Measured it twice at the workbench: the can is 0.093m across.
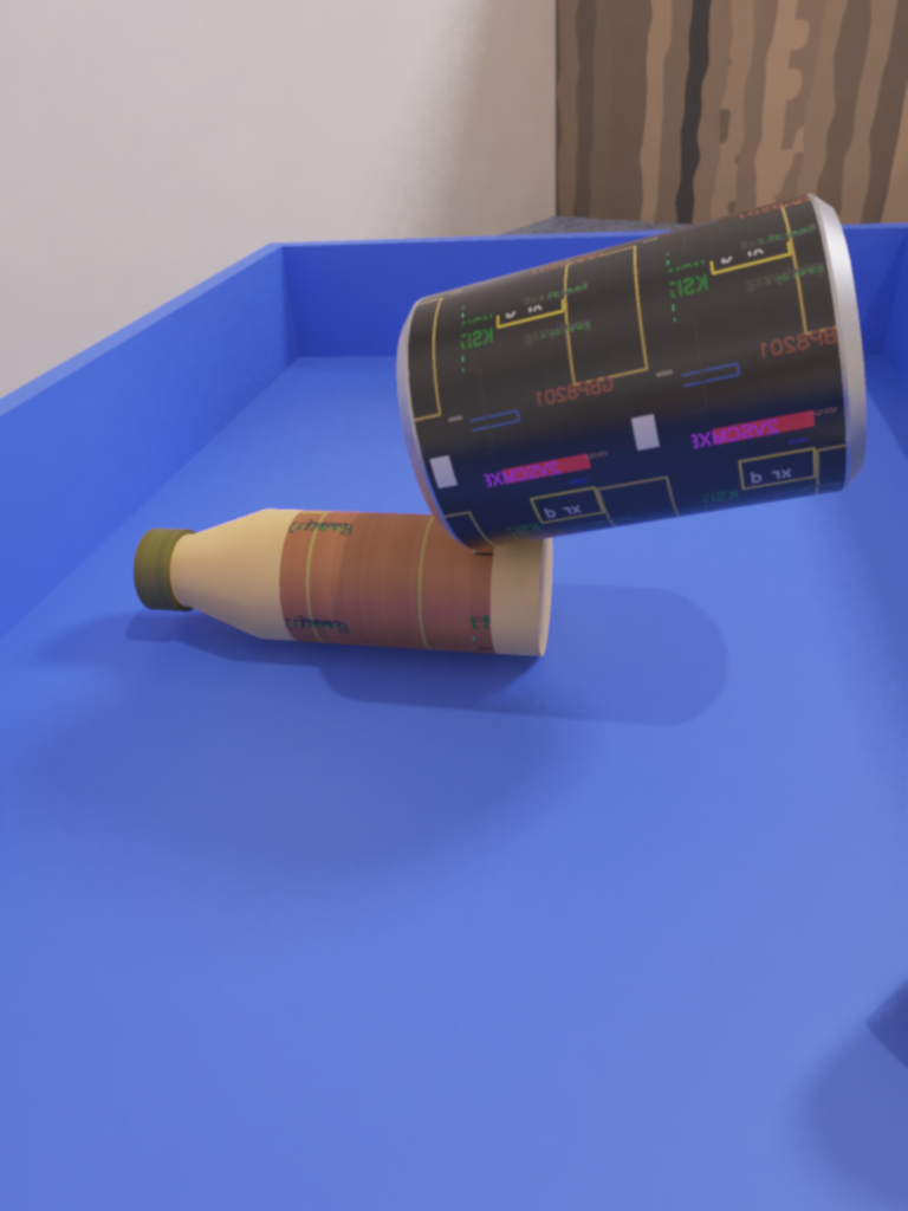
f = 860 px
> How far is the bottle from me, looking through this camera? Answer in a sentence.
It's 0.364m away.
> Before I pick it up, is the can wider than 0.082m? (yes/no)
yes
